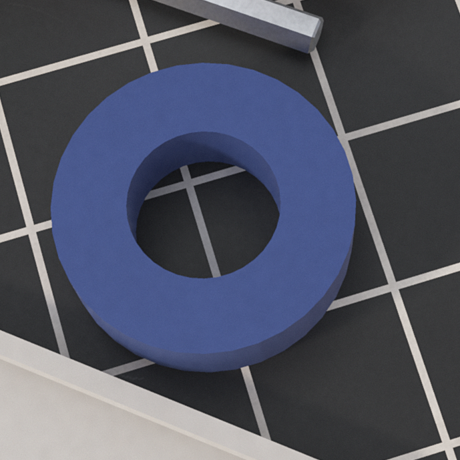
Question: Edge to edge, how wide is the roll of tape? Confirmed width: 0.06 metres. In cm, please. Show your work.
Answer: True size ≈ 6.0 cm (given)
No estimate is needed, so the answer is 6.0 cm.
